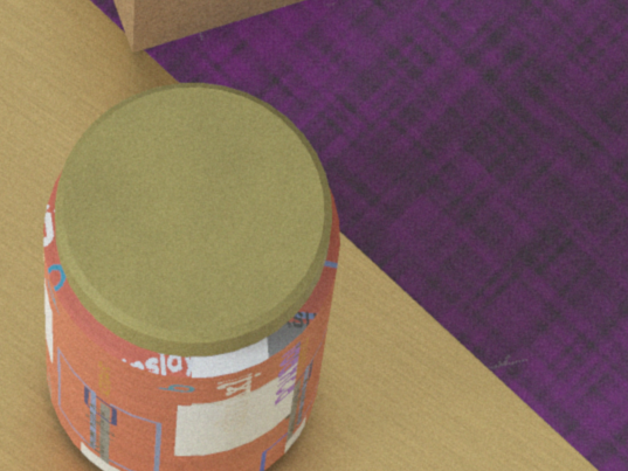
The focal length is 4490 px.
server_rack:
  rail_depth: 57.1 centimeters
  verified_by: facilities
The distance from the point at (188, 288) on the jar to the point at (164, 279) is 0.6 centimeters.
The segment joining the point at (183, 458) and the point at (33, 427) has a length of 5.9 centimeters.
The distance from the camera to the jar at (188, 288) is 107.3 centimeters.
